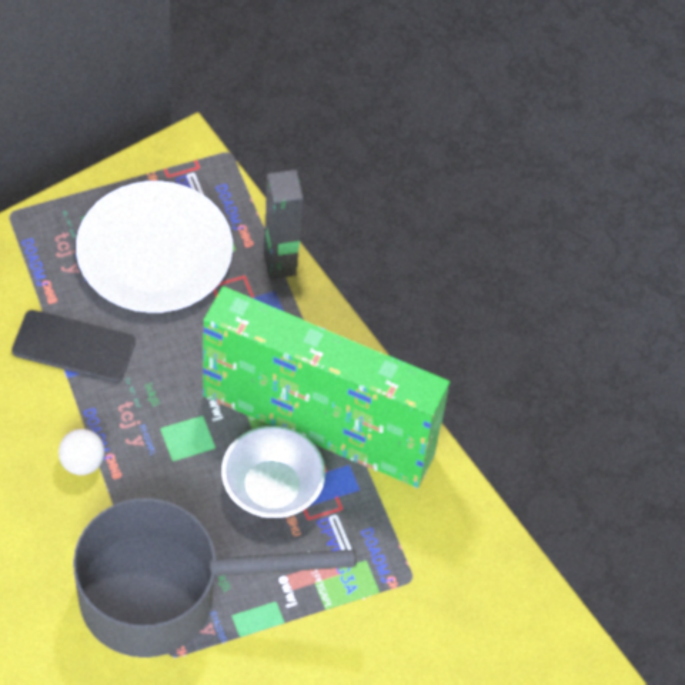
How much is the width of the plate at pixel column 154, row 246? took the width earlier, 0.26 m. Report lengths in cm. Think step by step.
Actual size ≈ 26.0 cm (as stated)
There's nothing to calculate: the width is 26.0 cm.
